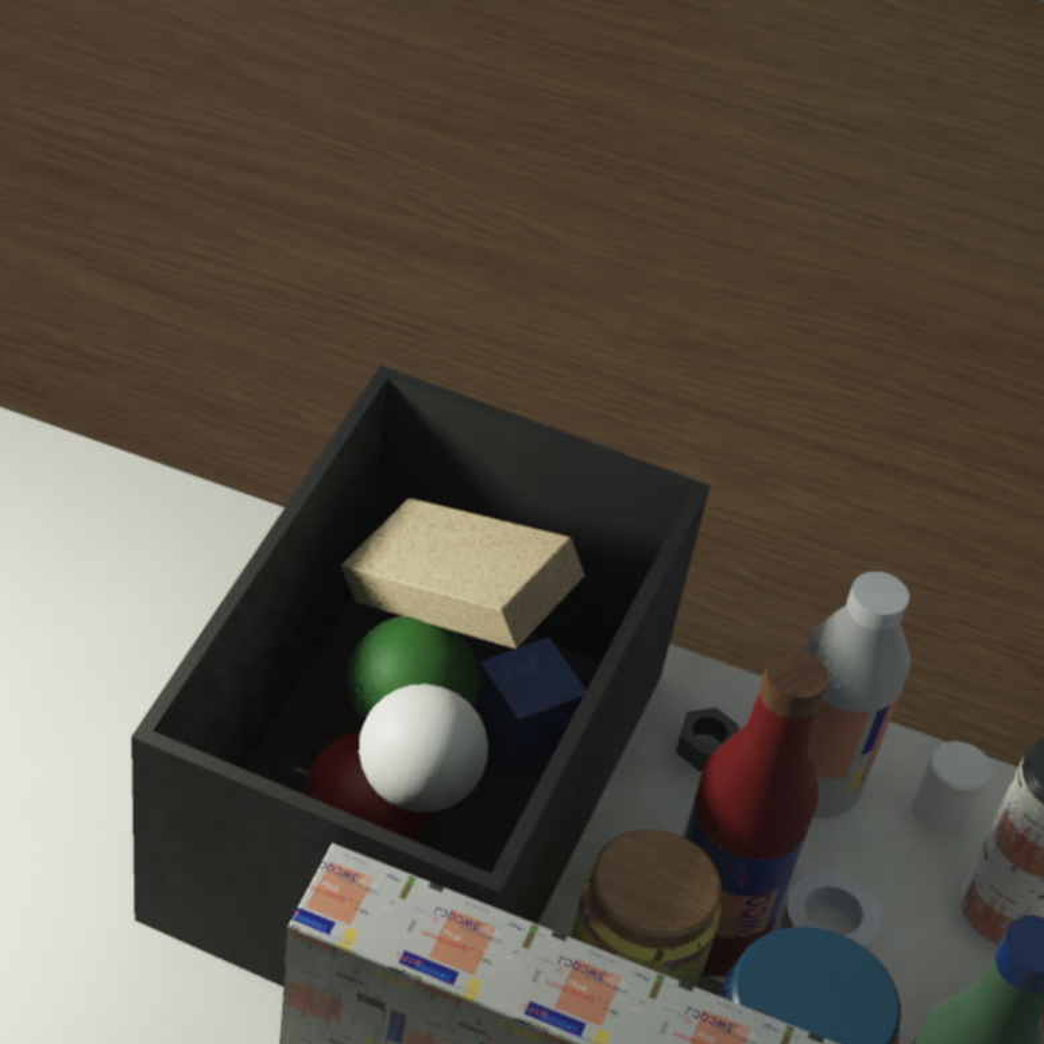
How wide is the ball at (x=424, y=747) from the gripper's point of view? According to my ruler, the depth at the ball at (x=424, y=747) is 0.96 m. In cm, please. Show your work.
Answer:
Distance ≈ 96.0 cm (your figure)
Endpoints: (360, 748), (486, 748)
Span in the image = 486 - 360 = 126 px
Focal length ≈ 2390 px
True span = distance × span in the image / focal length = 96.0 × 126 / 2390 = 5.1 cm
